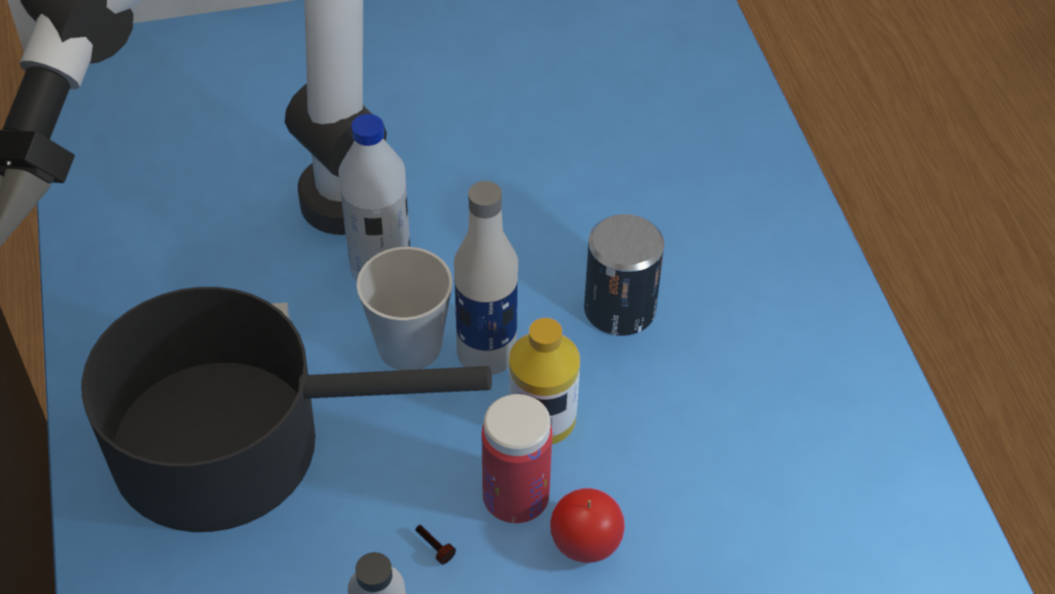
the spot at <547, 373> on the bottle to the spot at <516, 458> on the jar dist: 10 cm
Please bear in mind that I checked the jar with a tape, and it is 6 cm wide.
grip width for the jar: 6 cm
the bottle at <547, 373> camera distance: 138 cm
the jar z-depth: 131 cm
